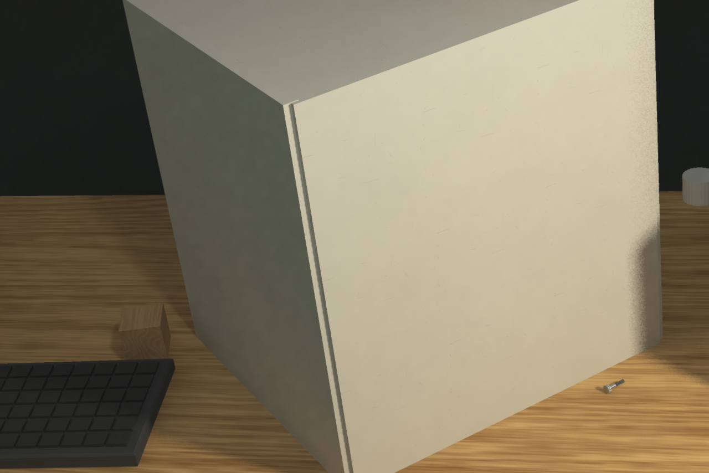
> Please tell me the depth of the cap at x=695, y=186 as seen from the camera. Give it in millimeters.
1407 millimeters.
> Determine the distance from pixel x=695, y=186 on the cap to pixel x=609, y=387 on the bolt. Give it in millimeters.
303 millimeters.
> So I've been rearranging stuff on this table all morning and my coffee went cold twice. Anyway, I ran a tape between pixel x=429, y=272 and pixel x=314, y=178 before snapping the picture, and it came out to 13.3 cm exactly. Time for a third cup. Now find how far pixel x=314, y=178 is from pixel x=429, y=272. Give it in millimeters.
133 millimeters.
